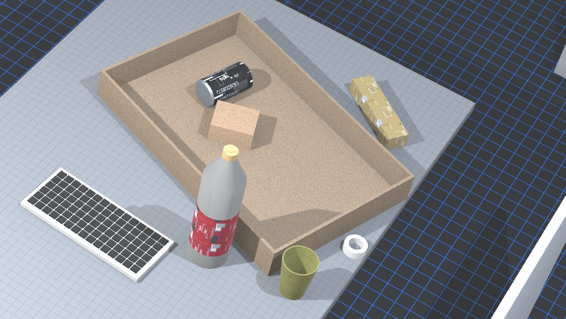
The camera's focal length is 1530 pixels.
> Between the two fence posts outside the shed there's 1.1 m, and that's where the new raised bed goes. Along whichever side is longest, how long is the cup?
0.11 m
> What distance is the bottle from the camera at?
2.98 m
